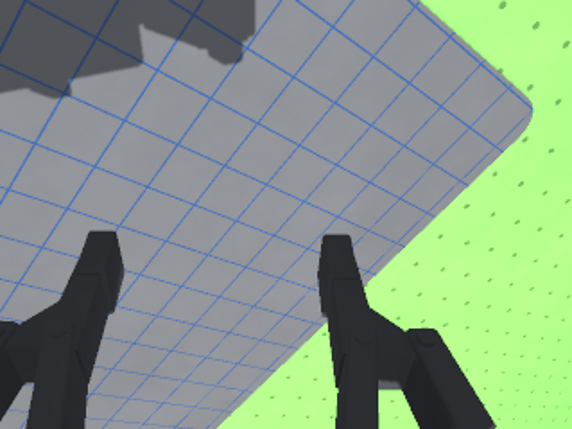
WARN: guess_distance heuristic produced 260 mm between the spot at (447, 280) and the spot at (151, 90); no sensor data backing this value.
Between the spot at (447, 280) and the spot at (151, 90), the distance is 258 mm.
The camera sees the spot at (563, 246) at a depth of 398 mm.
